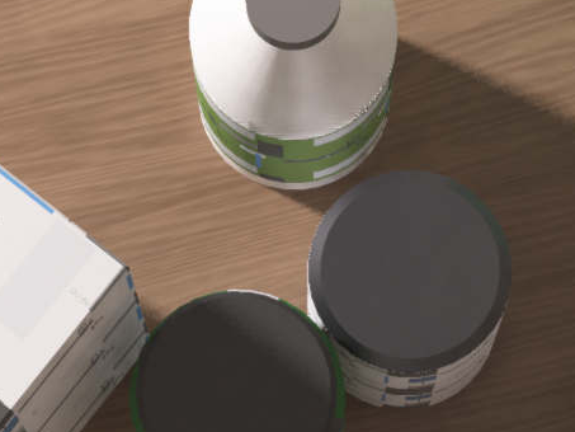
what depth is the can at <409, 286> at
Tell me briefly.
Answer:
About 4.7 ft from the camera.
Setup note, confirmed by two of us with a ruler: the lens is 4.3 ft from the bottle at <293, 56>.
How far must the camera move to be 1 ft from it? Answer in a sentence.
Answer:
It works out to 3.3 ft.
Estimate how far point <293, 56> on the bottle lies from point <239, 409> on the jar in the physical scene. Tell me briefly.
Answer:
Straight line: 0.3 ft.
